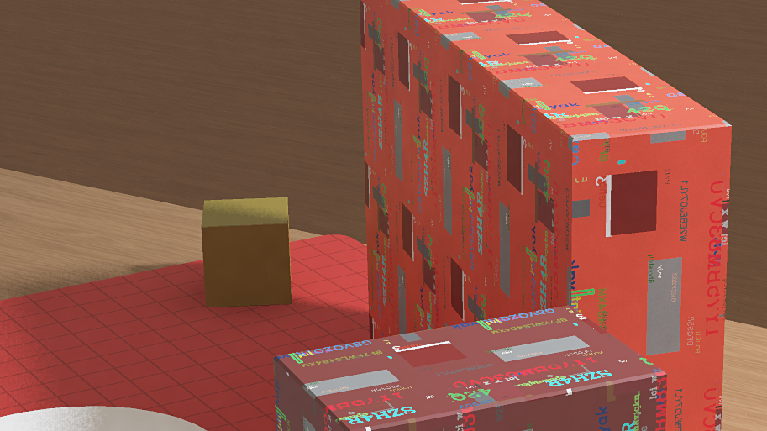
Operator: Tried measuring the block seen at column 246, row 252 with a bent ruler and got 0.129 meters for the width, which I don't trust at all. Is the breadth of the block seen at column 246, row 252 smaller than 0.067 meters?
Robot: yes
